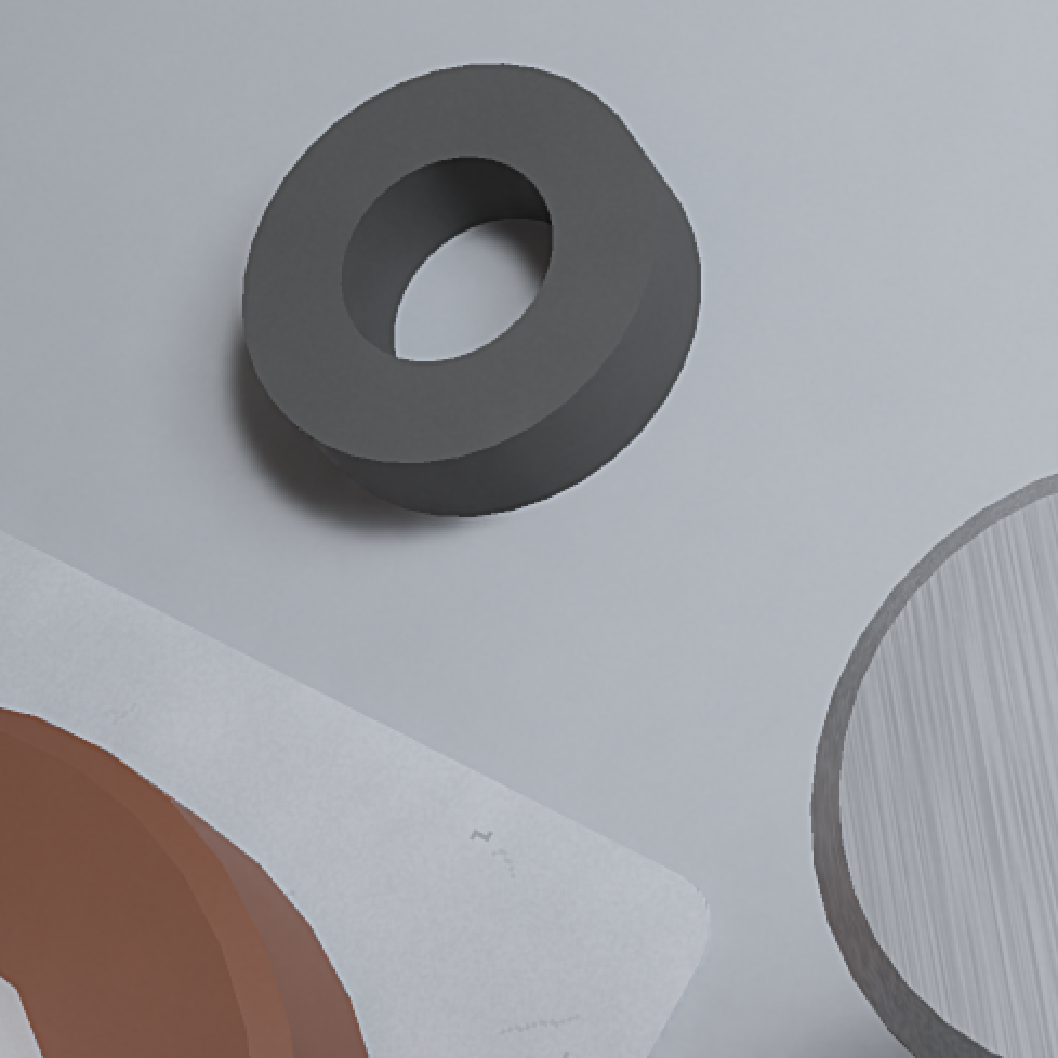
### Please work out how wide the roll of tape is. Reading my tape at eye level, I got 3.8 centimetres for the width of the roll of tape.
3.8 centimetres

